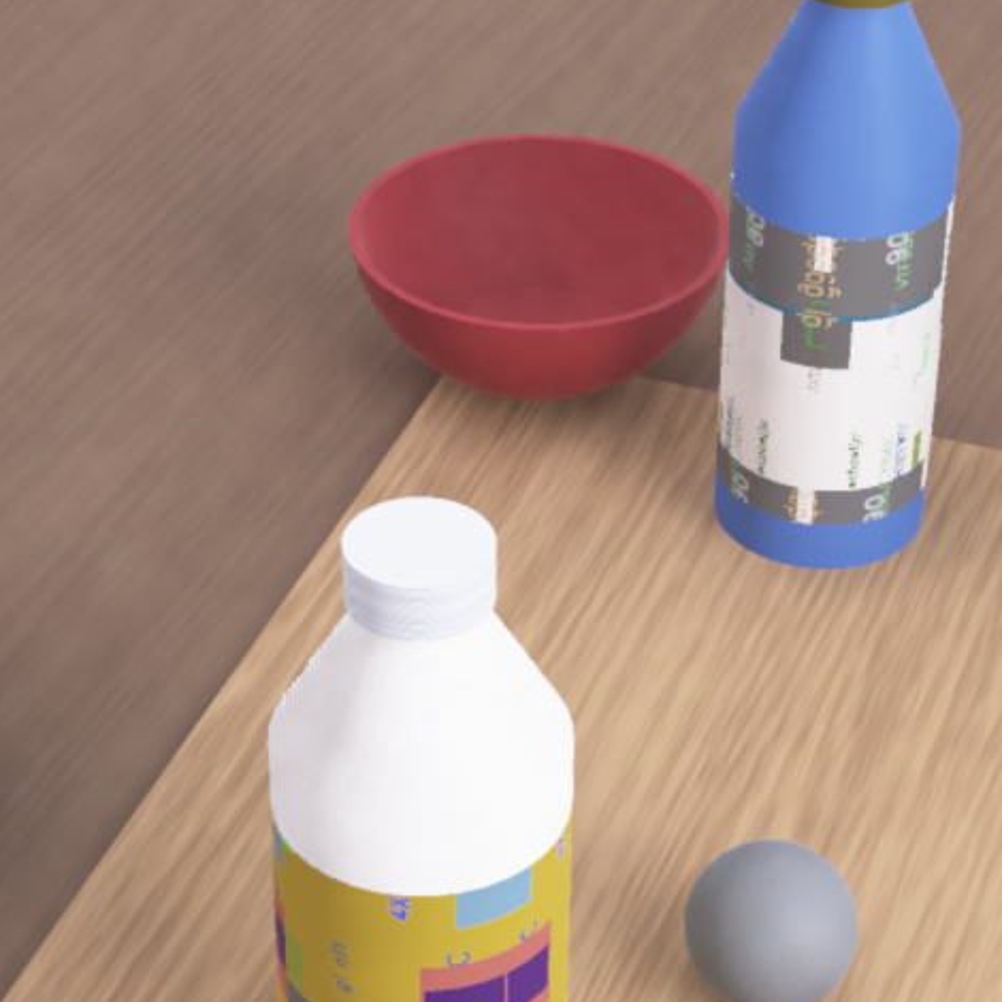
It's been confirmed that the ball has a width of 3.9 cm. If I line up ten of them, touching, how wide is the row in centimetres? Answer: It works out to 39 cm.
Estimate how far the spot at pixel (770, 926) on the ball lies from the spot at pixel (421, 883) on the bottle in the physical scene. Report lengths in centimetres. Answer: It comes to 11.6 cm.
